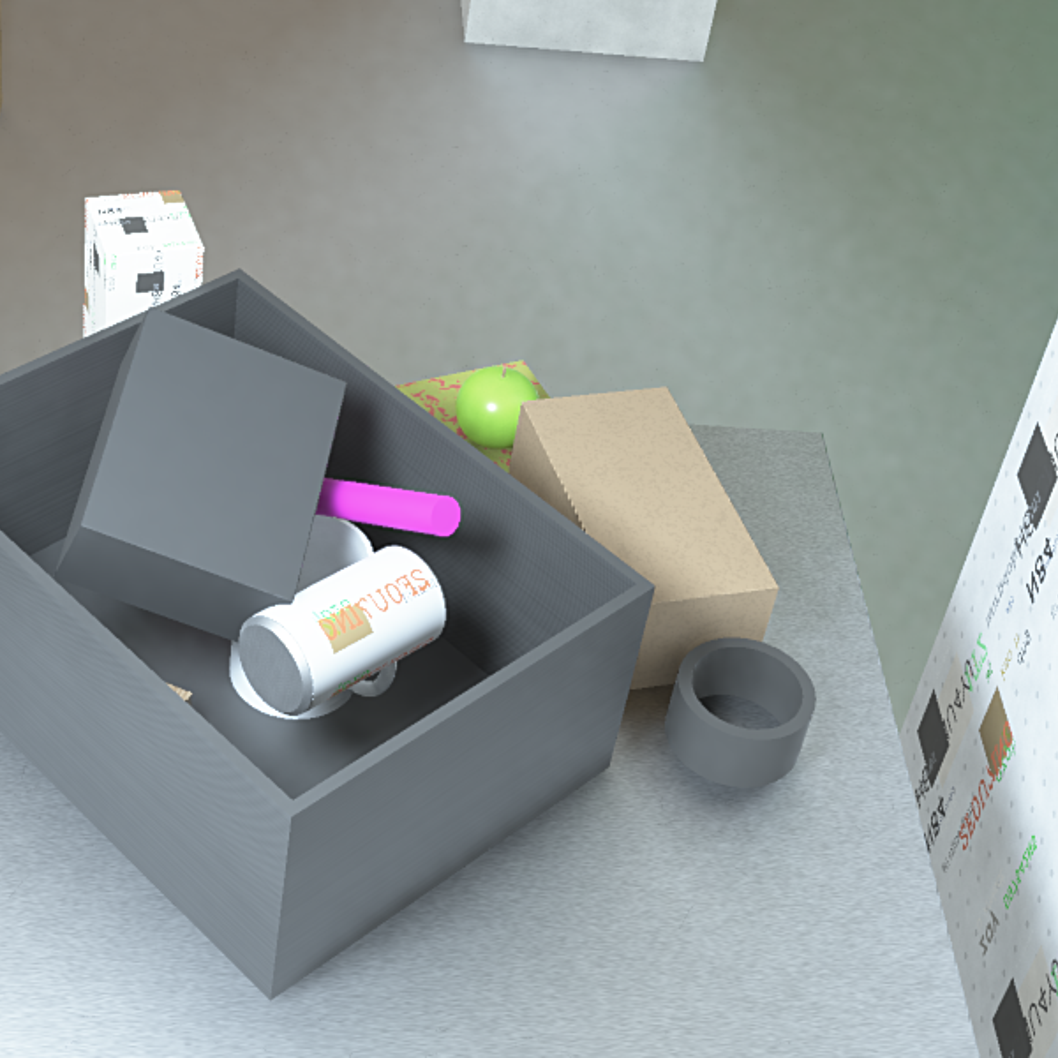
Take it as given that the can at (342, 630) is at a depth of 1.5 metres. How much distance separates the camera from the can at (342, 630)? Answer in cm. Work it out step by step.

Depth = 150.0 cm (your figure)
Answer: 150.0 cm
